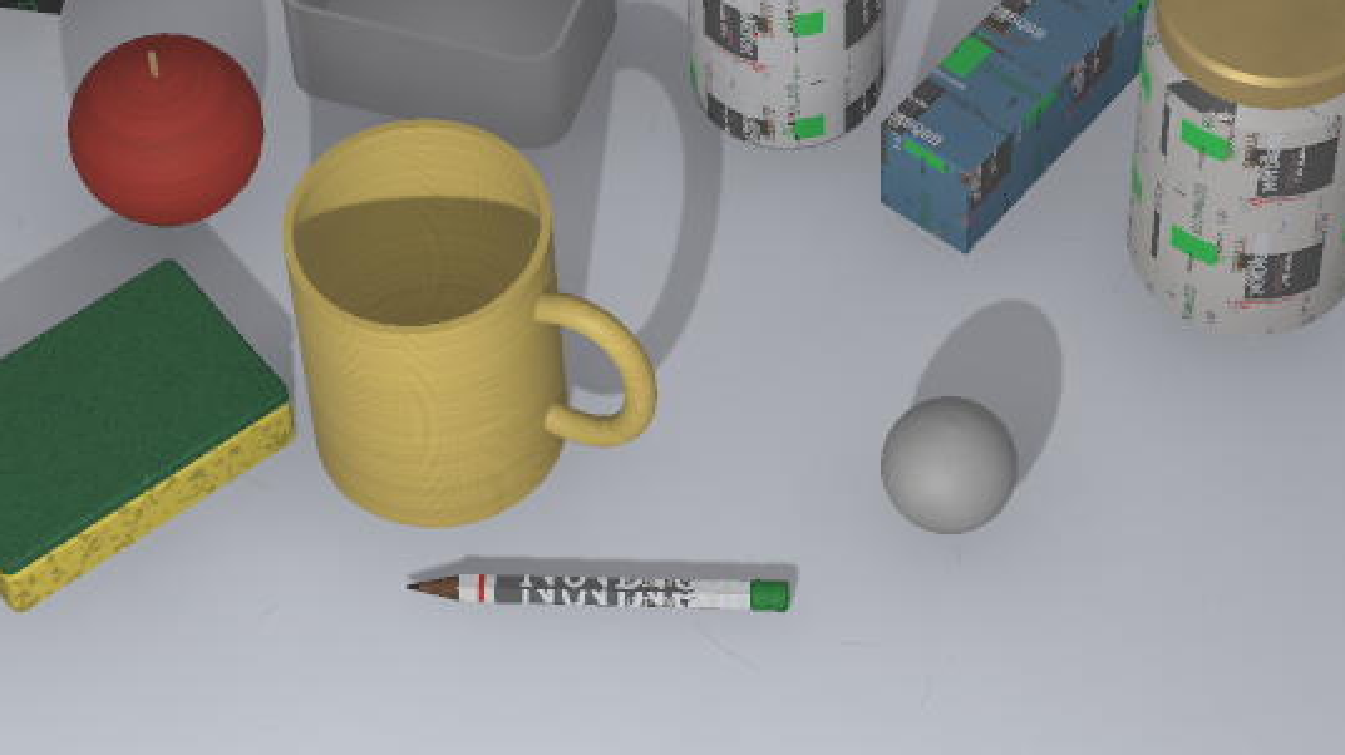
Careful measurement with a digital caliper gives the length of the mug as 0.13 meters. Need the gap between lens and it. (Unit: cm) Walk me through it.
Real size ≈ 13.0 cm, as given
Edge pixels: (338, 143), (530, 493)
Size in pixels = √((530 − 338)² + (493 − 143)²) = 399 px
Focal length ≈ 4340 px
Depth = focal length × real size / size in pixels = 4340 × 13.0 / 399 = 141.4 cm
